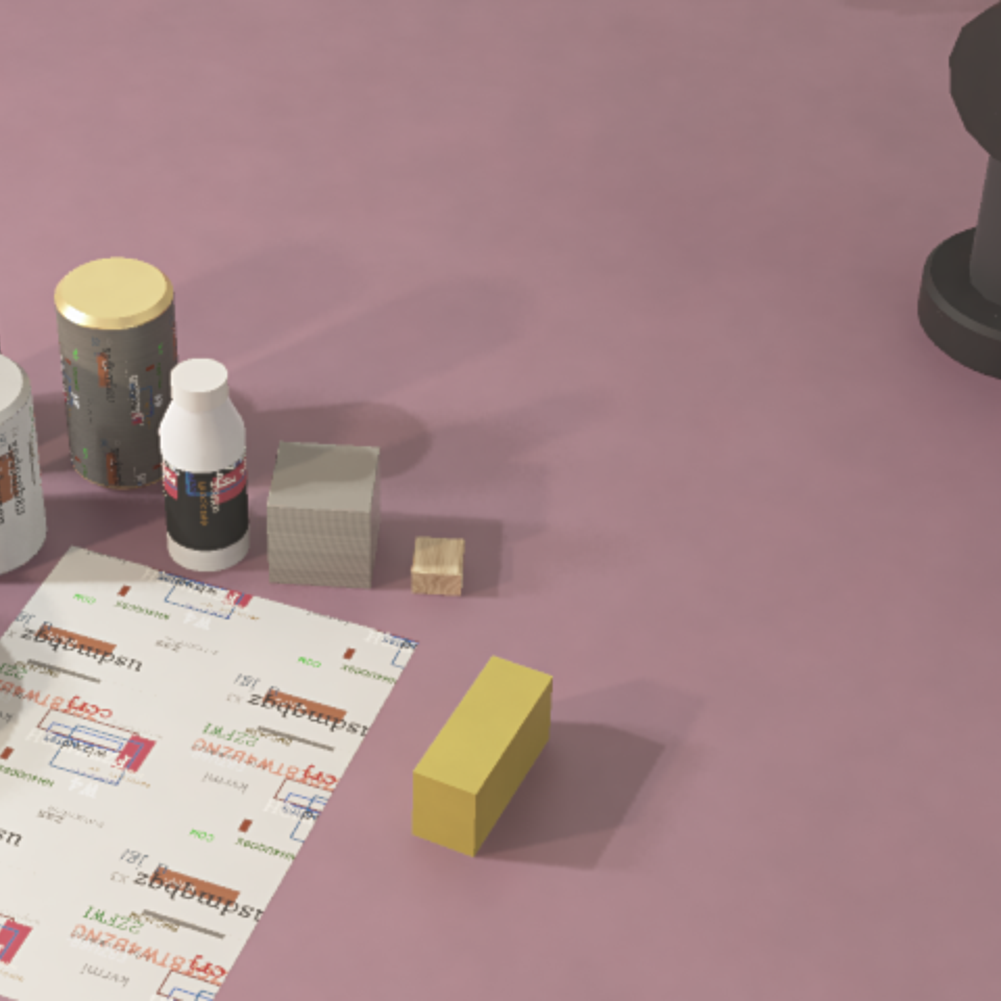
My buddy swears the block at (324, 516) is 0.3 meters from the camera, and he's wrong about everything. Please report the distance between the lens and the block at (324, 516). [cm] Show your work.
Real size: about 6.0 cm
Edges: (267, 515), (378, 515)
Size in the image = 378 - 267 = 111 px
Focal length: about 2550 px
Distance from the camera = focal length * real size / size in the image = 2550 * 6.0 / 111 = 137.8 cm
